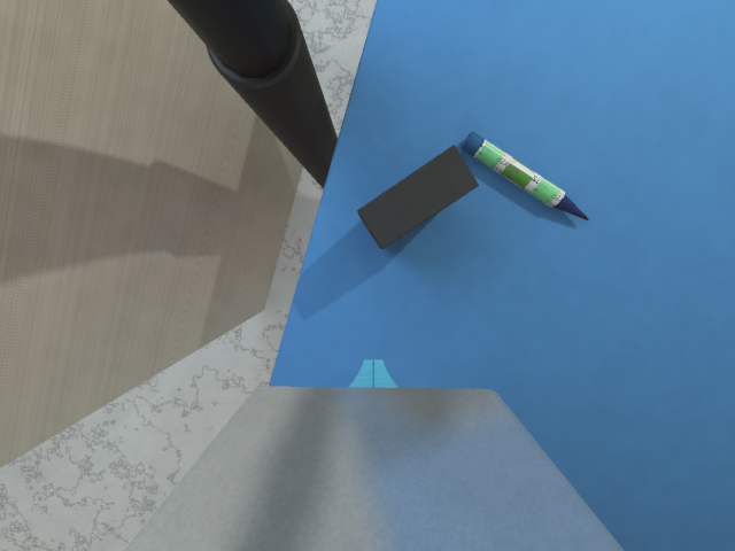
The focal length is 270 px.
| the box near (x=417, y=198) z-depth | 20.5 centimeters |
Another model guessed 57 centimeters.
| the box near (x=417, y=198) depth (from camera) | 20.5 centimeters |
